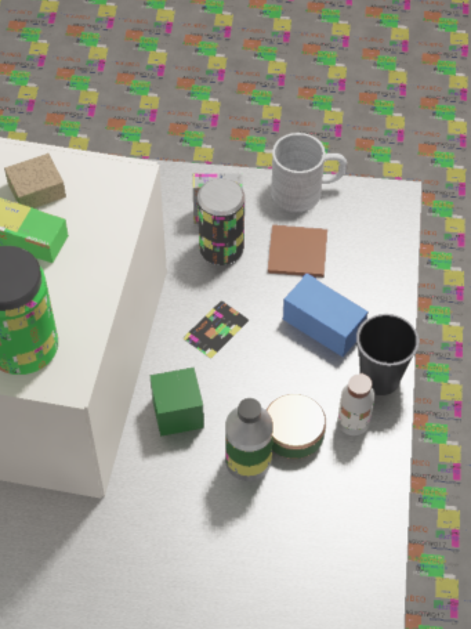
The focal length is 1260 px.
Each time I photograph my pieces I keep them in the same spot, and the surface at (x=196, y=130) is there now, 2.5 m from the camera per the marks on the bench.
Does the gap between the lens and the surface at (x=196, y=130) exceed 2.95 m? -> no
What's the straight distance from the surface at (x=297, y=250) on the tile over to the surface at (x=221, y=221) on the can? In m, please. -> 0.11
